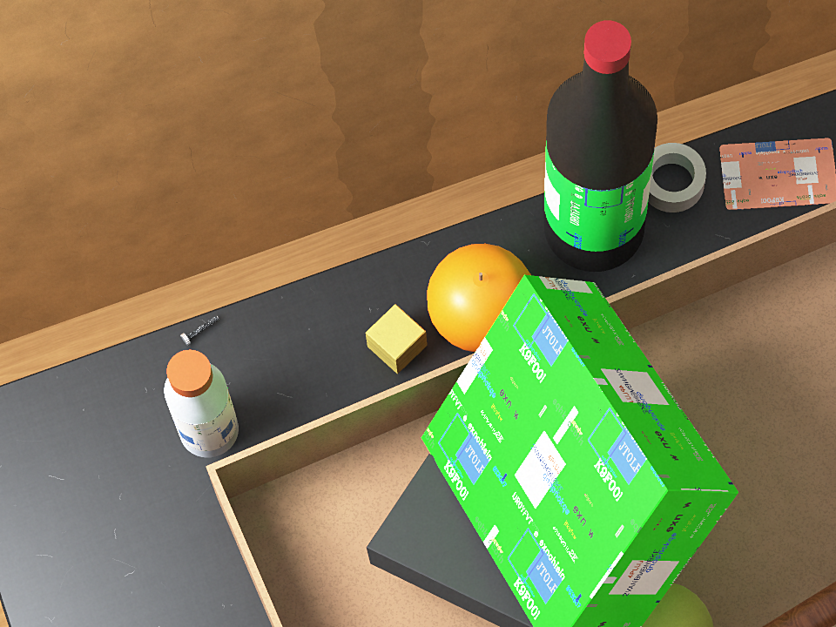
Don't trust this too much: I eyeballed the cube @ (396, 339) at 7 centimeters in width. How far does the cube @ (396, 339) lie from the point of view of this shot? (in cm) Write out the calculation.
Physical size ≈ 3.7 cm
Endpoints: (378, 356), (414, 320)
Size in the image = √((414 − 378)² + (356 − 320)²) = 51 px
Focal length ≈ 2600 px
Depth = focal length × physical size ÷ size in the image = 2600 × 3.7 ÷ 51 = 188.6 cm
